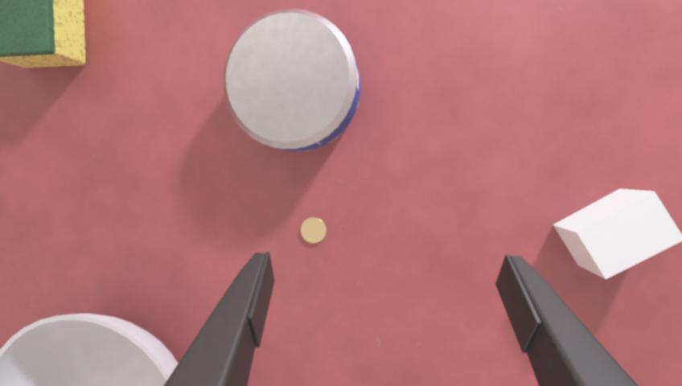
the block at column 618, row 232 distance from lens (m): 0.203
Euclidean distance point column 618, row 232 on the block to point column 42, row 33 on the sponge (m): 0.381
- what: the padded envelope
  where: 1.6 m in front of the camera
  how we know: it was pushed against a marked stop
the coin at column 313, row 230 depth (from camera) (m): 0.257
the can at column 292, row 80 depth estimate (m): 0.22
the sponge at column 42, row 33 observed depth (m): 0.246
